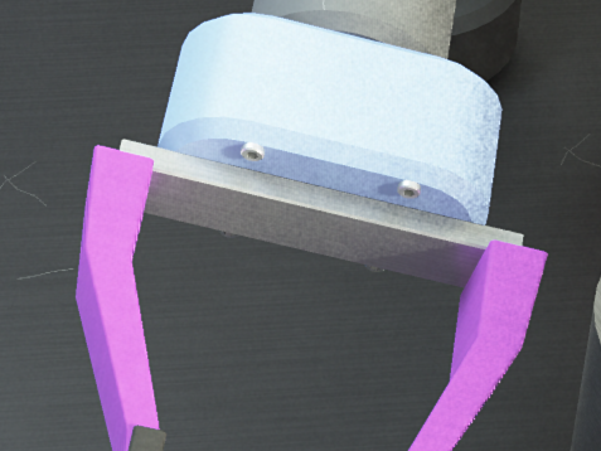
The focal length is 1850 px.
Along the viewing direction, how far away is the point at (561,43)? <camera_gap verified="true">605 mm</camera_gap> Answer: 605 mm.
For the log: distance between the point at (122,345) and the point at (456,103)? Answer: 81 mm.
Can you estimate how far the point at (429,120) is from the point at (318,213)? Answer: 28 mm.
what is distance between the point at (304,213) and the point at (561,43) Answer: 270 mm.
